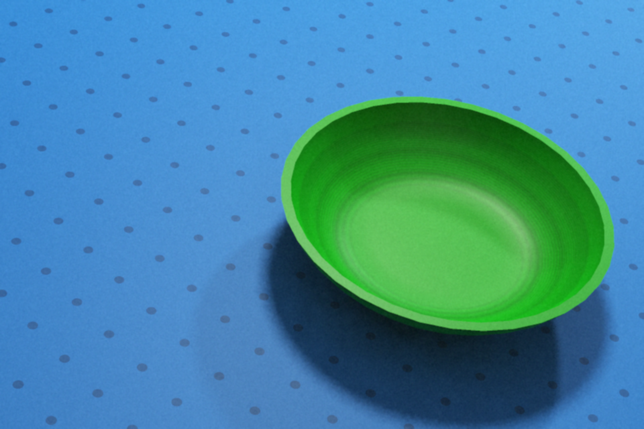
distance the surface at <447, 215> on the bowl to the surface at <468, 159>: 2.4 cm
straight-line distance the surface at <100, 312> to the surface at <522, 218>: 13.8 cm
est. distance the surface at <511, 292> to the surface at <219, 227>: 9.1 cm
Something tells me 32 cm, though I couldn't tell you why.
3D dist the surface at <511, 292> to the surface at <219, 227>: 9.1 cm
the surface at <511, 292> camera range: 40.3 cm
